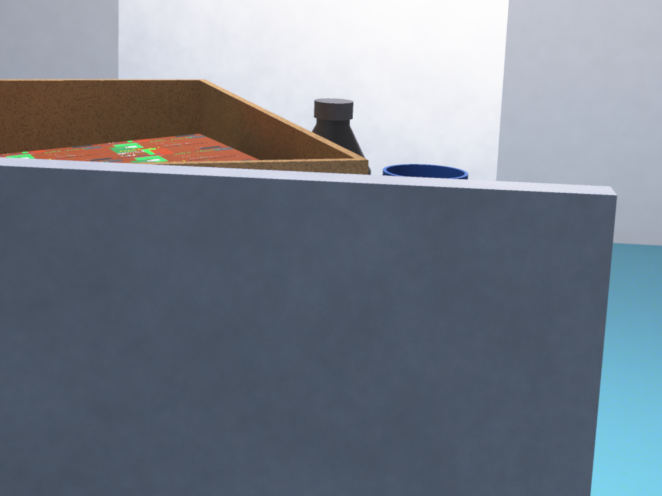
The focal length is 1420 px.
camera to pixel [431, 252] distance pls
Around 612 mm.
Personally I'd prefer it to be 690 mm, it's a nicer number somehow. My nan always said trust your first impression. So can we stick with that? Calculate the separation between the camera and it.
It's roughly 612 mm from the lens.
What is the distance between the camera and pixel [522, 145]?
It's roughly 4560 mm from the lens.
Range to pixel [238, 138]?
1105 mm or so.
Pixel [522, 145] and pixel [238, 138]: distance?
Looks like 3532 mm.
